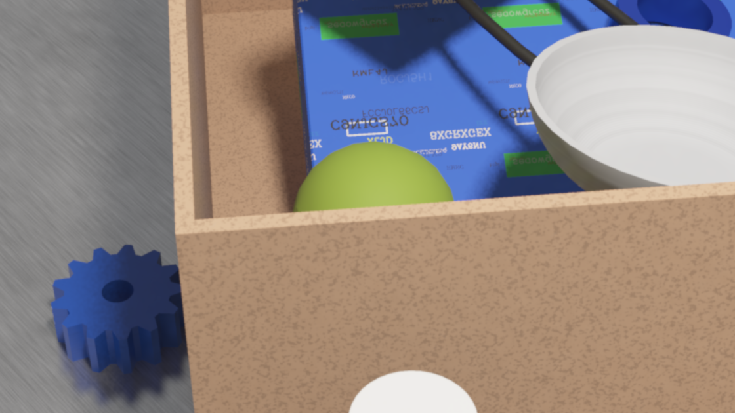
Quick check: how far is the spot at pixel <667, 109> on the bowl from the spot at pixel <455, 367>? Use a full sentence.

The Euclidean distance from the spot at pixel <667, 109> on the bowl to the spot at pixel <455, 367> measures 0.166 m.

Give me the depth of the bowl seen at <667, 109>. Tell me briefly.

The bowl seen at <667, 109> sits 0.618 m from the camera.

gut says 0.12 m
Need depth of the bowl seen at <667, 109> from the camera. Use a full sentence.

Measured from the camera, the bowl seen at <667, 109> is 0.618 m away.

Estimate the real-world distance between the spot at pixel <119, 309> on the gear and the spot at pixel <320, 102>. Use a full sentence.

Measured in 3D, the distance from the spot at pixel <119, 309> on the gear to the spot at pixel <320, 102> is 0.122 m.

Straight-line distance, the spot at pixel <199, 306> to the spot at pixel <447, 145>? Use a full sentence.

The 3D distance between the spot at pixel <199, 306> and the spot at pixel <447, 145> comes to 0.237 m.

